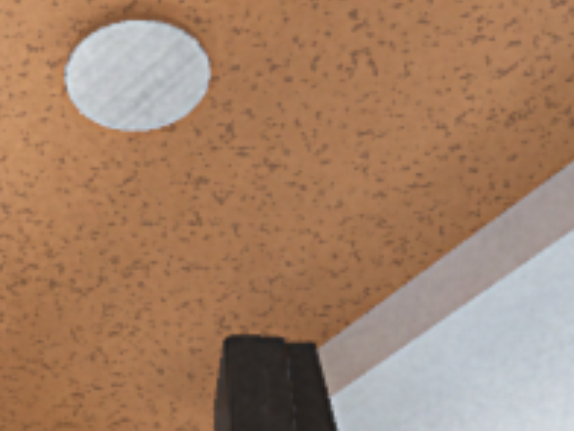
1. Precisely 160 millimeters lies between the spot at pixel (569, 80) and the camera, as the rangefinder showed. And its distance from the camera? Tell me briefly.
Using the given value, 160 millimeters.
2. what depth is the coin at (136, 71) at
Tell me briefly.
That's 145 millimeters.
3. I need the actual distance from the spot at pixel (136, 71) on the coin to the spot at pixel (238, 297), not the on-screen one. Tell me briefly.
52 millimeters
